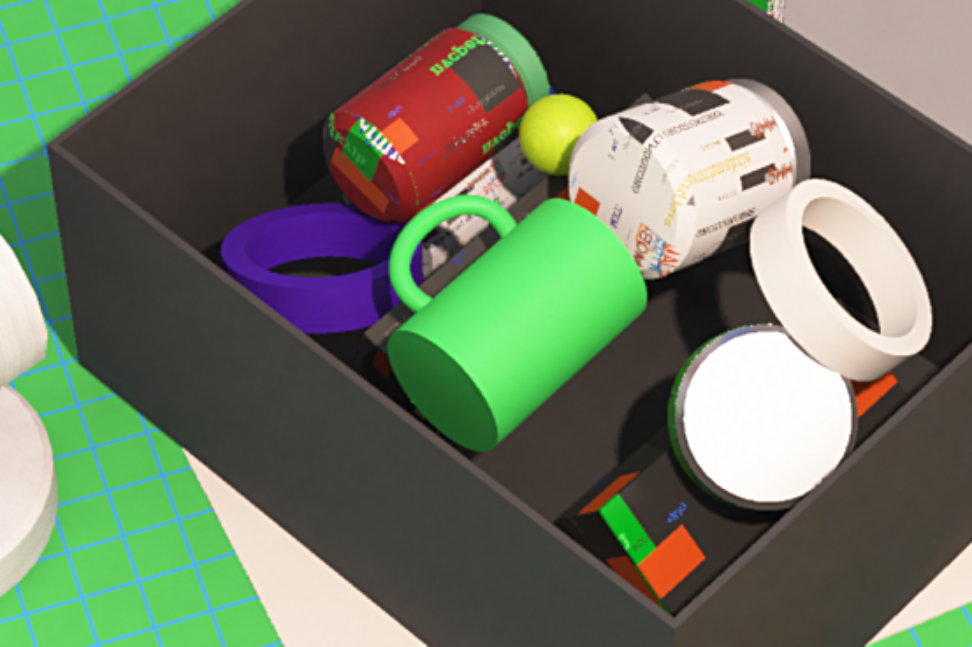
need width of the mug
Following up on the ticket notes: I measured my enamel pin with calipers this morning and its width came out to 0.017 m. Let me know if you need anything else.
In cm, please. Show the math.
Depth ≈ 170.0 cm
Endpoints: (399, 382), (587, 211)
Apparent span = √((587 − 399)² + (382 − 211)²) = 254 px
Focal length ≈ 3620 px
True span = depth × apparent span ÷ focal length = 170.0 × 254 ÷ 3620 = 11.9 cm
